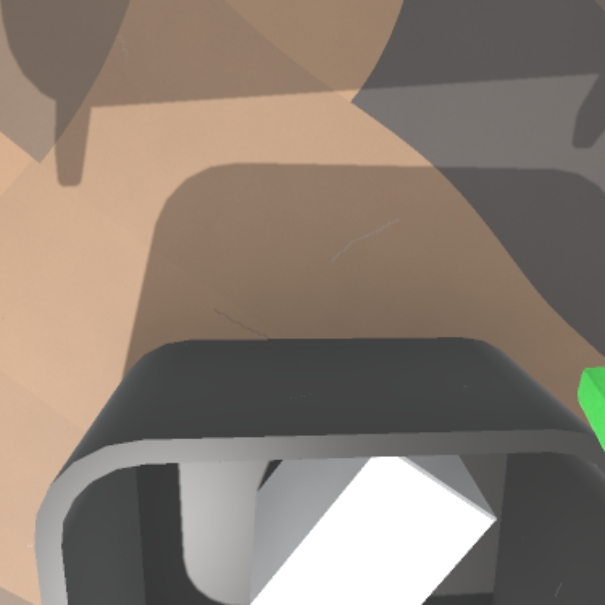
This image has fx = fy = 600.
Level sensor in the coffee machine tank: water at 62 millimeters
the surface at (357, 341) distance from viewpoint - 157 millimeters.
